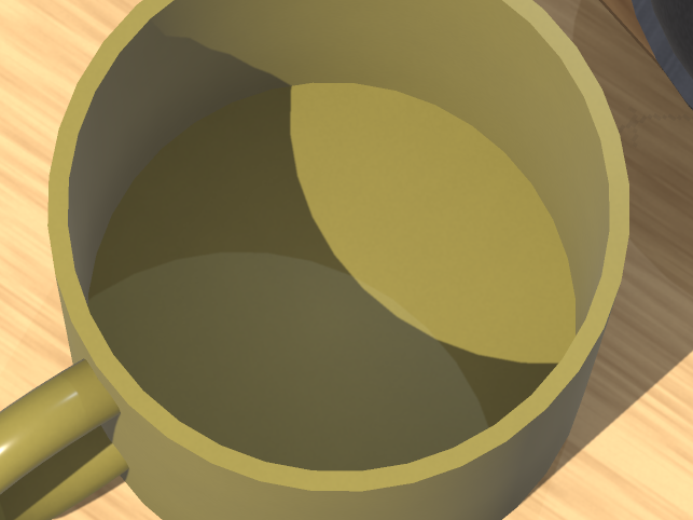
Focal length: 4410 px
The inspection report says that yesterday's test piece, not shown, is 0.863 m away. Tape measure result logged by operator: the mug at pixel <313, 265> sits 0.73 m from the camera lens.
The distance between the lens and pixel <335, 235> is 0.731 m.
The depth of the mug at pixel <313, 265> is 0.73 m.
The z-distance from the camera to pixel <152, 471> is 0.687 m.
